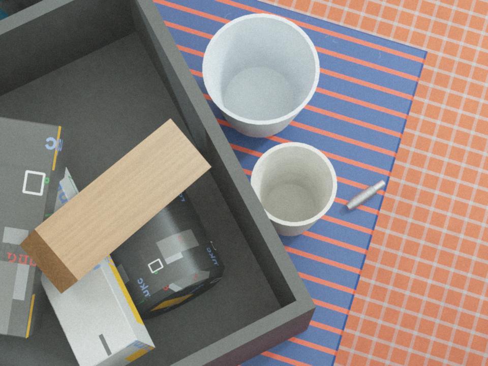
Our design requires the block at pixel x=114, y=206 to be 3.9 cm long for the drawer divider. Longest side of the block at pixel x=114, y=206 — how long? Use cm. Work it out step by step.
Depth ≈ 92.9 cm
Opposite edges: (40, 268), (189, 141)
Apparent size = sqrt((189 - 40)^2 + (268 - 141)^2) = 196 px
Focal length ≈ 1300 px
Actual size = depth * apparent size / focal length = 92.9 * 196 / 1300 = 14.0 cm
